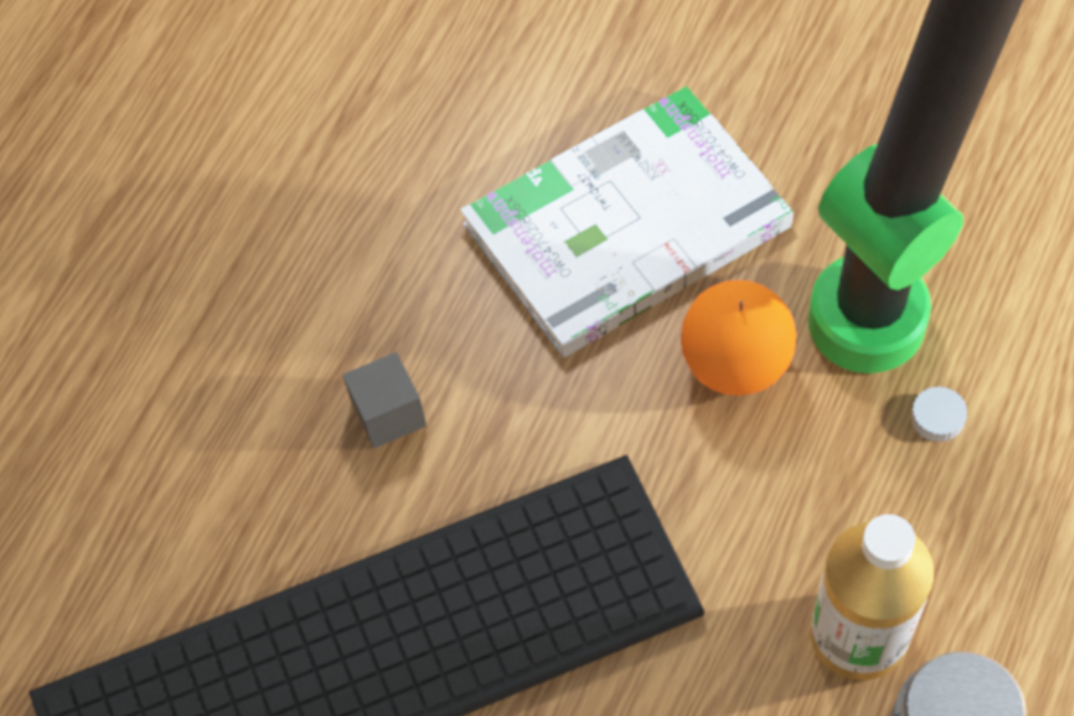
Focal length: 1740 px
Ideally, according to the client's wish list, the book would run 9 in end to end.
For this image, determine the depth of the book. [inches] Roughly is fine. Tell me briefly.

The book is at a depth of 51 in.

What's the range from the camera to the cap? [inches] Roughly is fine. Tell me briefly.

In camera coordinates, the cap has a depth of 49 in.

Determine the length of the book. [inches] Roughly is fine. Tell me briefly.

The overall length of the book works out to 8 in.

